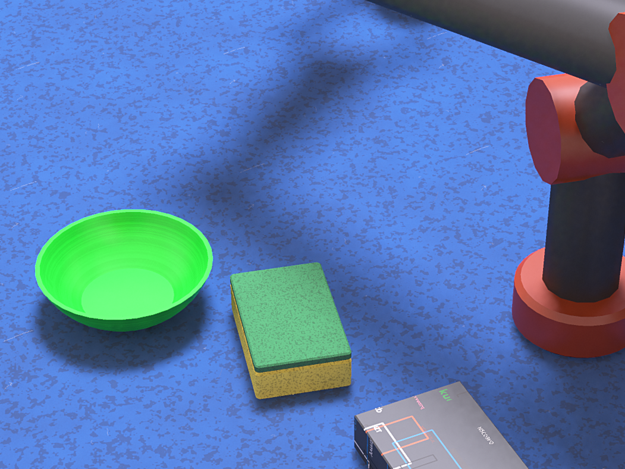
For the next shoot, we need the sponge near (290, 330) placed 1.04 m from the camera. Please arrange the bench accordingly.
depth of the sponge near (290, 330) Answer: ~1.063 m
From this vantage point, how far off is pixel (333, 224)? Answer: ~1.201 m
